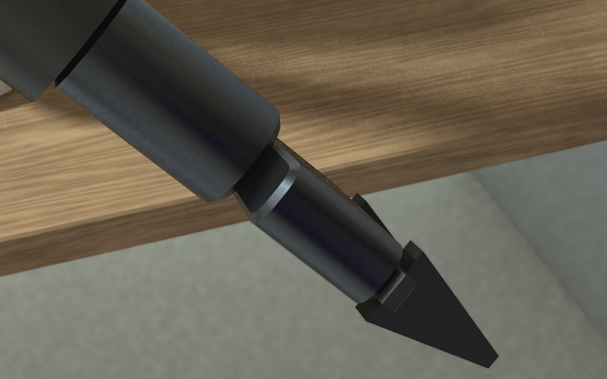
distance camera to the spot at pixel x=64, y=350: 1.7 meters
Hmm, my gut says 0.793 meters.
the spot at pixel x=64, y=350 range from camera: 1.7 meters
